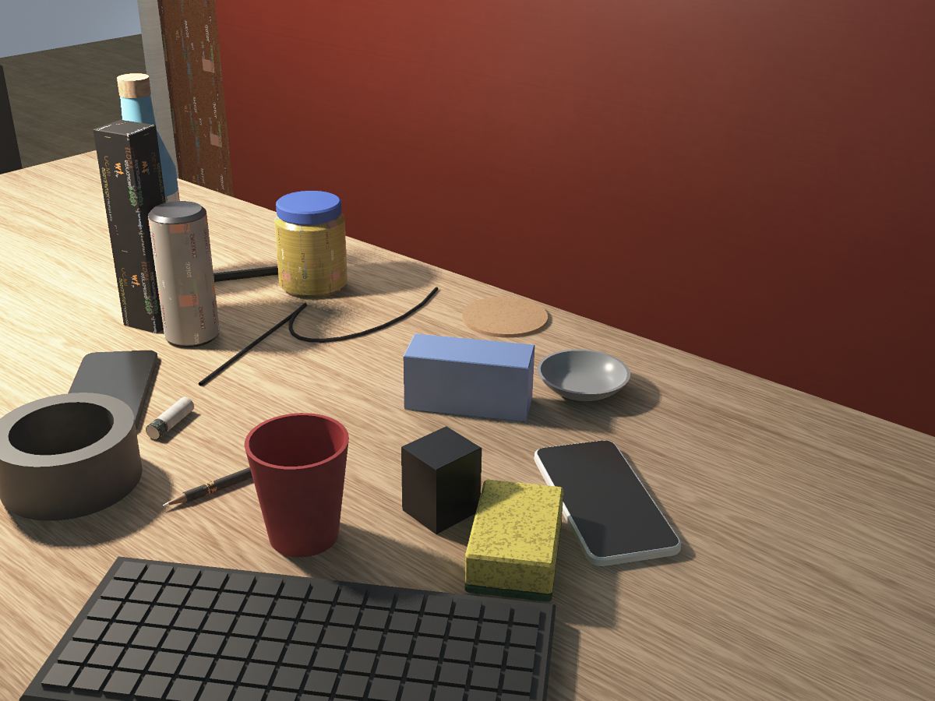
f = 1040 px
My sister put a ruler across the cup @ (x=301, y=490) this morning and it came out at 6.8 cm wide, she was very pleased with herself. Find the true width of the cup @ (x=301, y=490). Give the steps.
True span ~ 6.8 cm (as stated)
Answer: 6.8 cm
